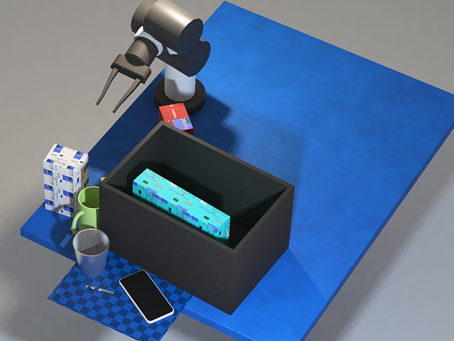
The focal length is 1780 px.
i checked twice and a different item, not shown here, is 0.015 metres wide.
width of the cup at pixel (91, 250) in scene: 0.08 metres
